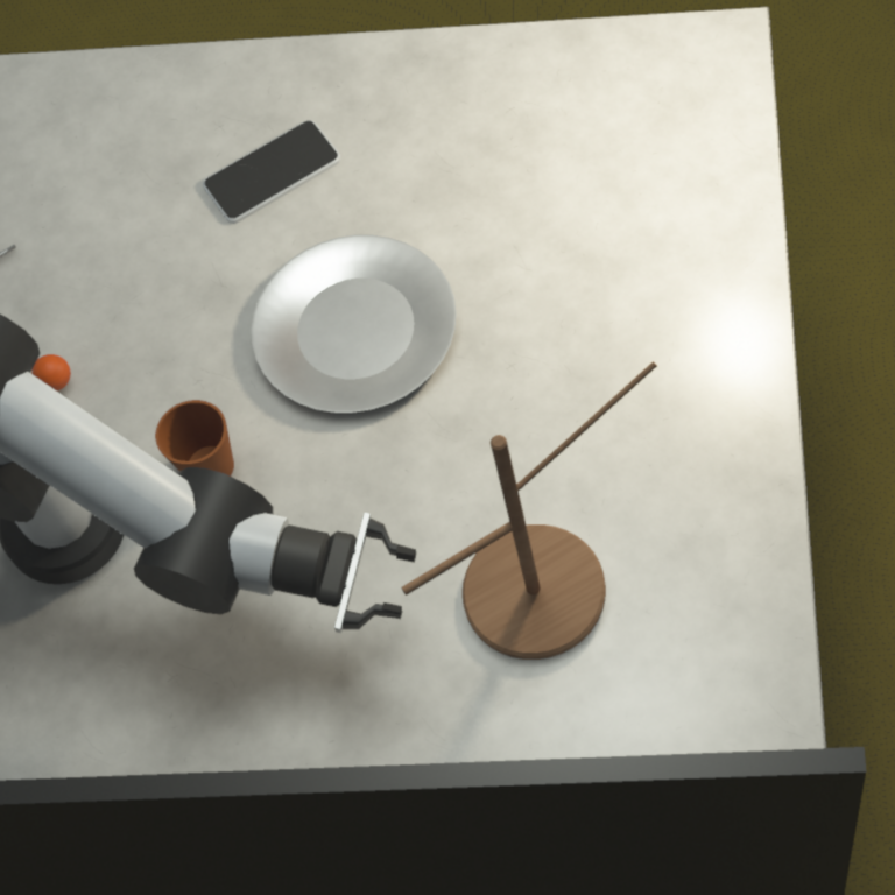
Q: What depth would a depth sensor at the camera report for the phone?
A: Seen from the camera, the phone lies at a depth of 218 cm.
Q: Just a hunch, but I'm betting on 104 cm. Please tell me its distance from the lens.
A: The scene depth at the phone is 218 cm.
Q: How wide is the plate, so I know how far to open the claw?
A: Width-wise, the plate comes in at 22 cm.
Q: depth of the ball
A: The camera sees the ball at a depth of 205 cm.
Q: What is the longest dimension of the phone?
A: The longest visible dimension of the phone is 14 cm.
